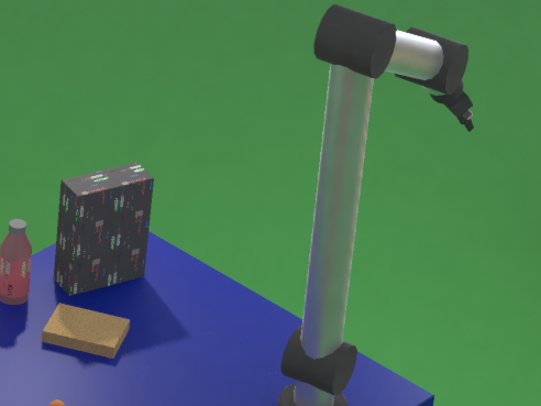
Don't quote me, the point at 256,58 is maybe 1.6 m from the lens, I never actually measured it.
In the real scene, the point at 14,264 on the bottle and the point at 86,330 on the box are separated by 0.17 m, point to point.
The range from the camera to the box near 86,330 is 4.65 m.
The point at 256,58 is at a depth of 6.98 m.
